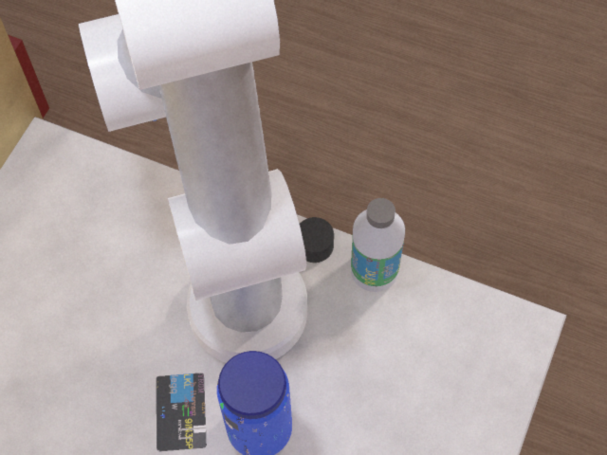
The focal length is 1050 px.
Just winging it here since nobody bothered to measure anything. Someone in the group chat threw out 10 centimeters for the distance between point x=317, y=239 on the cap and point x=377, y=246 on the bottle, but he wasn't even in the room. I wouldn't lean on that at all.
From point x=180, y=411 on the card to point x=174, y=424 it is 1.5 centimeters.
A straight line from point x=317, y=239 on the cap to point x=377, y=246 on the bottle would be 11.4 centimeters long.
